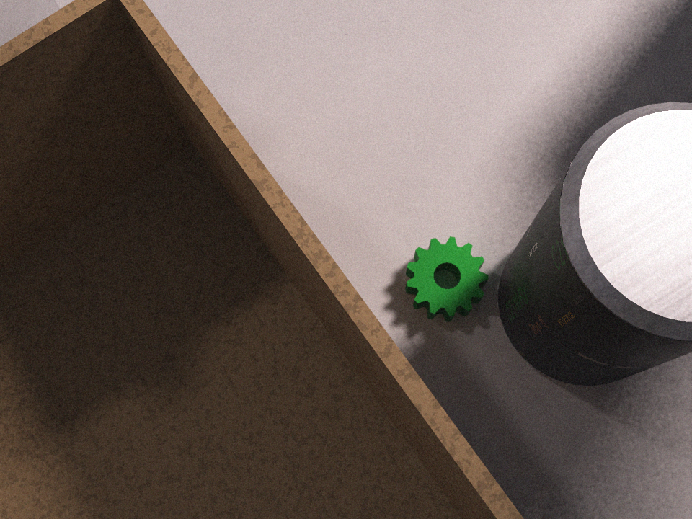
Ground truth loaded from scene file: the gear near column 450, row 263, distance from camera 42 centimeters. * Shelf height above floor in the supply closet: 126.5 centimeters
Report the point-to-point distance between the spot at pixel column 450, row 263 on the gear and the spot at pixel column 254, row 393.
11.2 centimeters.

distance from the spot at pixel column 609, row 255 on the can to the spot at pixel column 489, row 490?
8.3 centimeters.

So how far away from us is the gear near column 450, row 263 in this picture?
42 centimeters.

